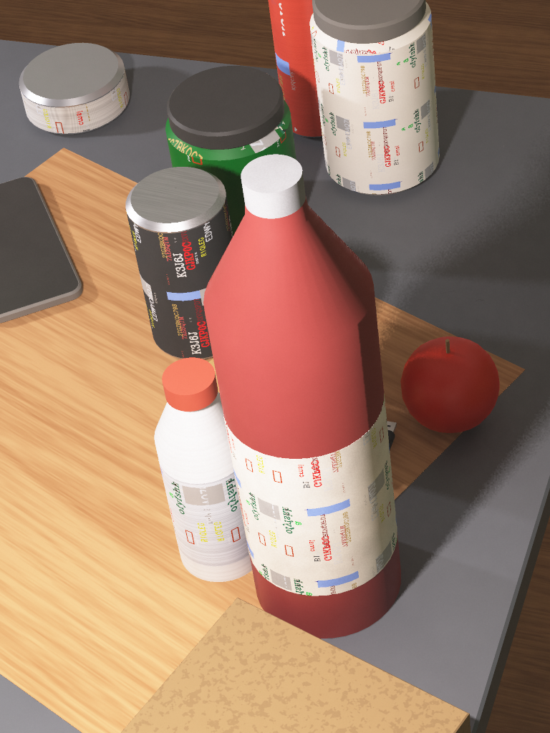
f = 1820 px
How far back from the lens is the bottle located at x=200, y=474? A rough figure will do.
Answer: 1.04 metres
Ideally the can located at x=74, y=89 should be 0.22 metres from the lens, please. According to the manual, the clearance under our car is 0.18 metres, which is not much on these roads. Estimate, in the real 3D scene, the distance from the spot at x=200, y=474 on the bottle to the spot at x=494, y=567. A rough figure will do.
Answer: 0.19 metres
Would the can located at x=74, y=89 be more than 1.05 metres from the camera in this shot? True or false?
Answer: True
